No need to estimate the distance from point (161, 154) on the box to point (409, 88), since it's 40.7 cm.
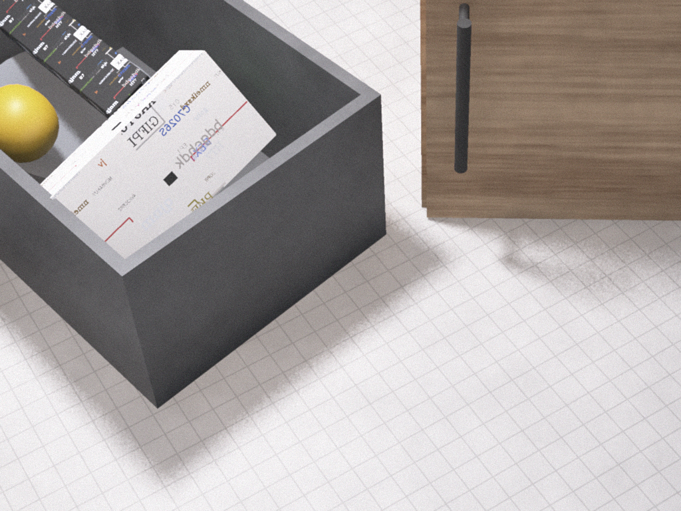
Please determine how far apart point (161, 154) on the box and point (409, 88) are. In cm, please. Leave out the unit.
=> 40.7
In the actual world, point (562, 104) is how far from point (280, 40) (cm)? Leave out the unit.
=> 27.4
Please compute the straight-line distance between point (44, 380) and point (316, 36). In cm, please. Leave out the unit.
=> 54.2
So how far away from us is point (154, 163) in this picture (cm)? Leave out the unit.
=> 124.1
